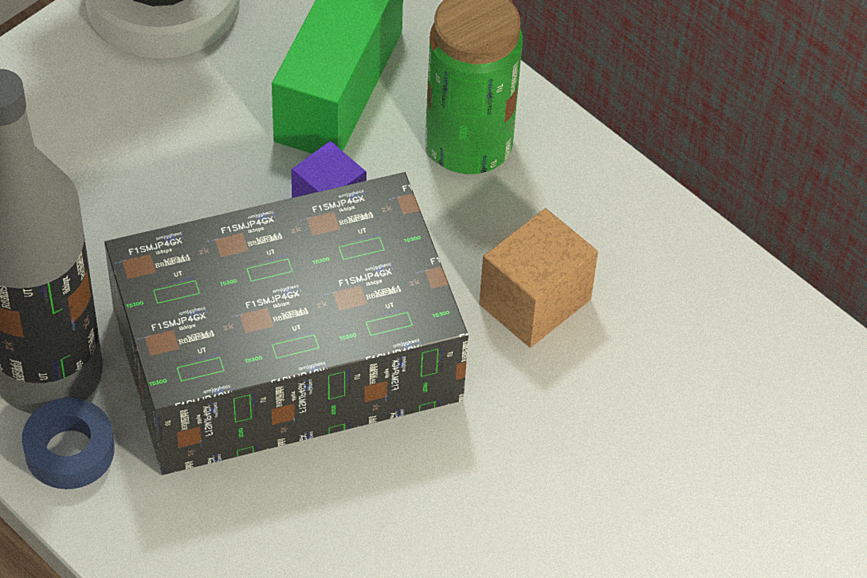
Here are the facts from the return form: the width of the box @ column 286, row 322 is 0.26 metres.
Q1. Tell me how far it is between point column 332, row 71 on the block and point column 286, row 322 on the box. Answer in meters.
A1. 0.27 metres

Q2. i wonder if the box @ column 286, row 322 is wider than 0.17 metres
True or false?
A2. true

